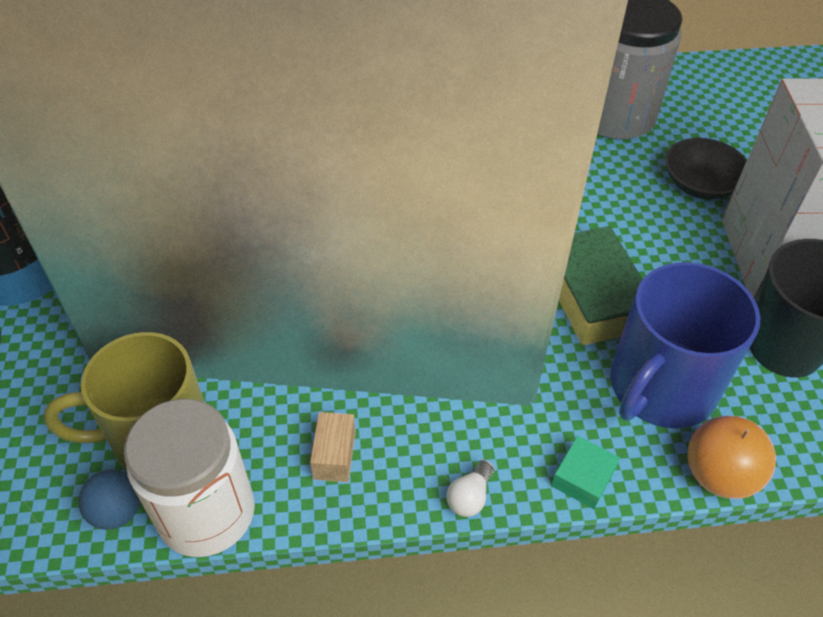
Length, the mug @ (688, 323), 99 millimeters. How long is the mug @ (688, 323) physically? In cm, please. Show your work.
Real size = 9.9 cm (your figure)
There's nothing to calculate: the length is 9.9 cm.
